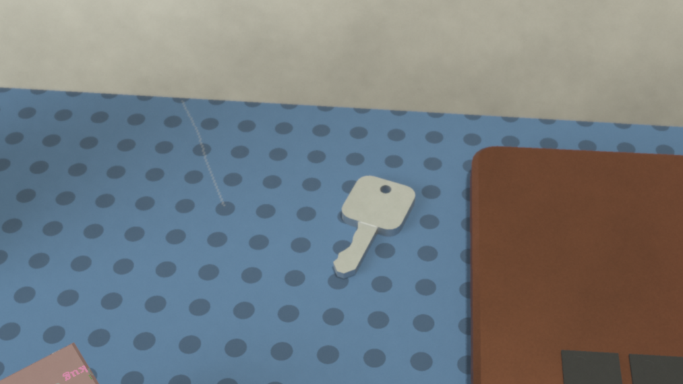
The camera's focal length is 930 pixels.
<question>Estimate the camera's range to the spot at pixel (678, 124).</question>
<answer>about 52.8 cm</answer>
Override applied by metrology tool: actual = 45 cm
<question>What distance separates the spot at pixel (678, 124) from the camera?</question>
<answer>45 cm</answer>
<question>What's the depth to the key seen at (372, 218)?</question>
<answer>about 26.5 cm</answer>
